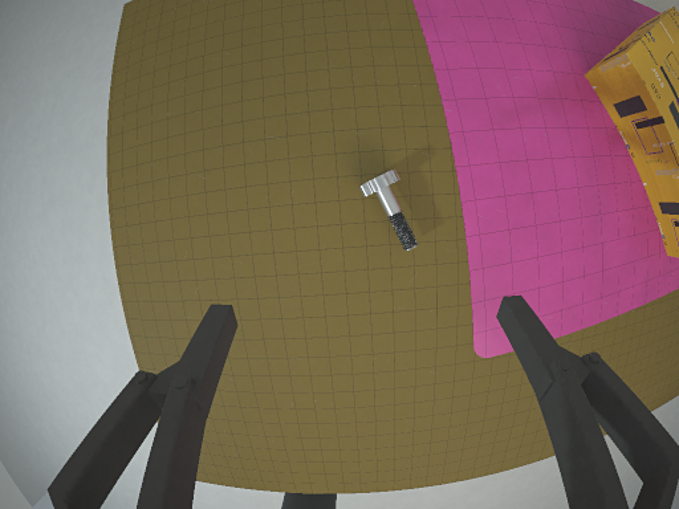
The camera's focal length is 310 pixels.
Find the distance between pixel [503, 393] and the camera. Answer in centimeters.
24.8 centimetres
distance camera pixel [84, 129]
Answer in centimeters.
91.6 centimetres
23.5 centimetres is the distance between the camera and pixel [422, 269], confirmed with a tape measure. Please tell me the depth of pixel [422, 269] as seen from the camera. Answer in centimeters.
23.5 centimetres
